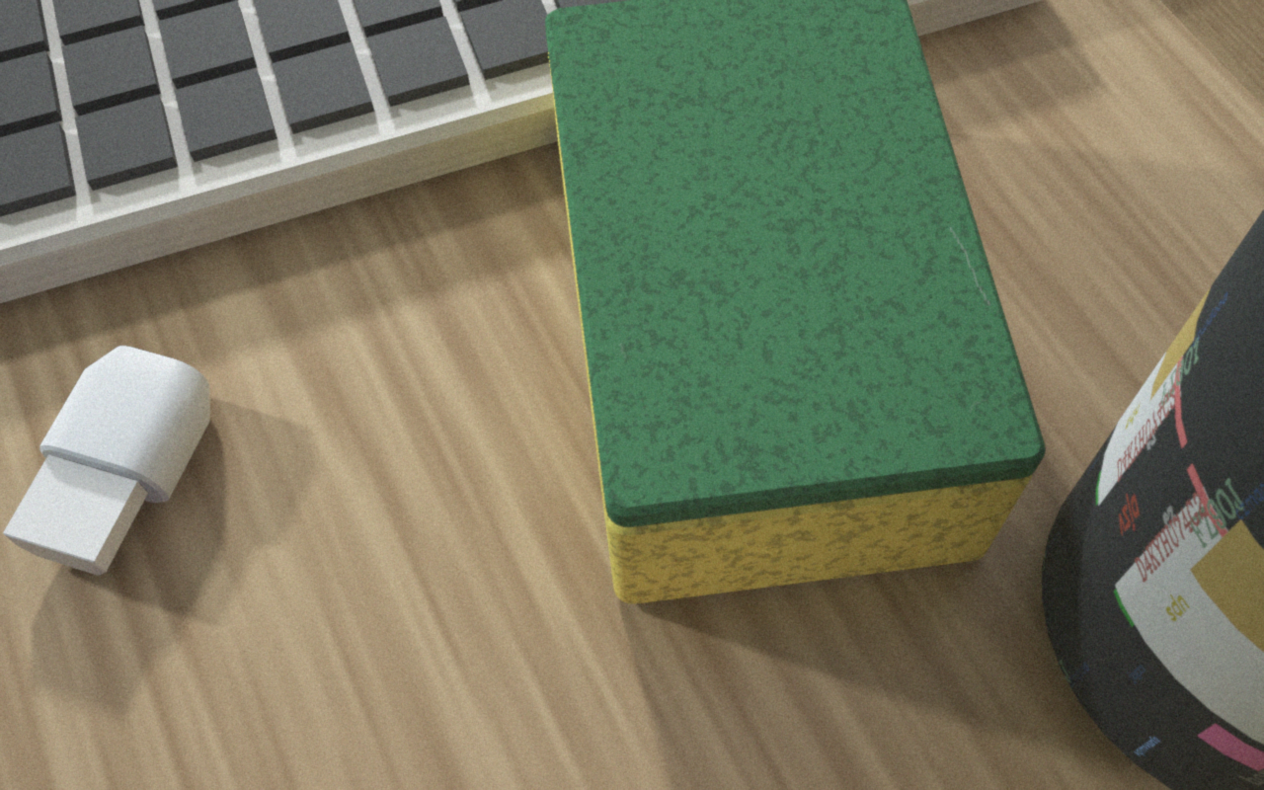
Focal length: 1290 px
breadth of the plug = 2 centimetres
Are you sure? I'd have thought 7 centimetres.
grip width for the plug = 2 centimetres
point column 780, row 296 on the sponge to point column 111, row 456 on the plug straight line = 11 centimetres
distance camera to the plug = 21 centimetres
